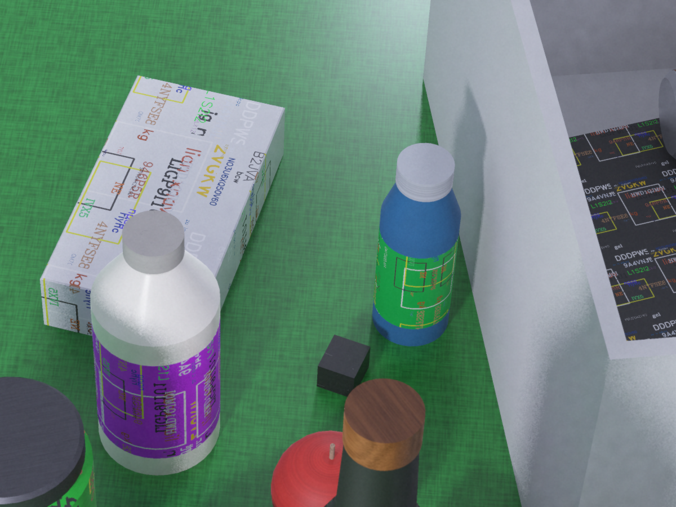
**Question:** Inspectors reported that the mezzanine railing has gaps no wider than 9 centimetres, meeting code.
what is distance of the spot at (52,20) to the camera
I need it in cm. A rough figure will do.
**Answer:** The depth is 138 centimetres.

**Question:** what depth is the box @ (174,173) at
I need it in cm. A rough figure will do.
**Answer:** 125 centimetres.

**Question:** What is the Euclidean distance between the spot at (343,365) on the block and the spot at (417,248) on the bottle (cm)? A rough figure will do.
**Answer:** approx 8 centimetres

